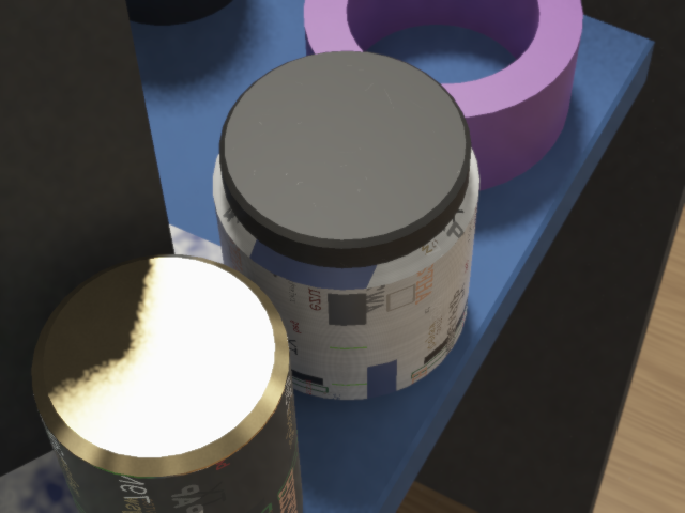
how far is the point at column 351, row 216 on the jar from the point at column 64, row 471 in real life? 11.7 centimetres.
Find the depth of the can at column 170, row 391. 41.1 centimetres.
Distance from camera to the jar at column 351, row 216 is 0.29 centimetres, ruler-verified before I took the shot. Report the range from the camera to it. That 0.29 centimetres doesn't fit this picture. I'd estimate 45.9 centimetres.
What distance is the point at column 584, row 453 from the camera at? 119.9 centimetres.
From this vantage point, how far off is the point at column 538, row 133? 57.7 centimetres.
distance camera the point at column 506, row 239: 57.3 centimetres.
